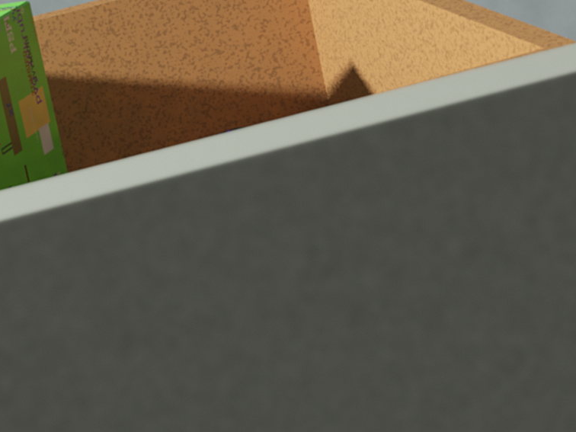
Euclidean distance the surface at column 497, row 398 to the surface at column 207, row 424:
54 millimeters
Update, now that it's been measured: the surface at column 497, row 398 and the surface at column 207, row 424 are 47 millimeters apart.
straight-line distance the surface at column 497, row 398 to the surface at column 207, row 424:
47 millimeters
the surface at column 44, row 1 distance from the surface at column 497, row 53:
2576 millimeters
